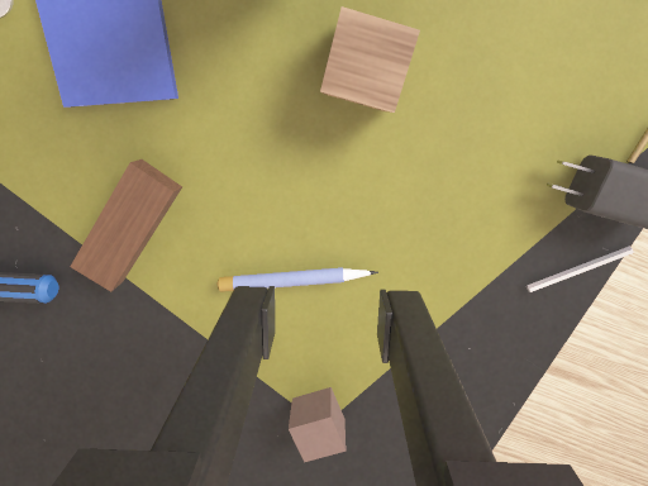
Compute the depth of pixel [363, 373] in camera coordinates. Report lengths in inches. 10.8 in.
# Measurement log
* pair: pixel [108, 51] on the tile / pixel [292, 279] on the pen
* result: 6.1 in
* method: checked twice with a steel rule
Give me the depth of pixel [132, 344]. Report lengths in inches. 10.7 in.
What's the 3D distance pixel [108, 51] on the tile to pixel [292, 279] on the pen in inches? 6.1 in.
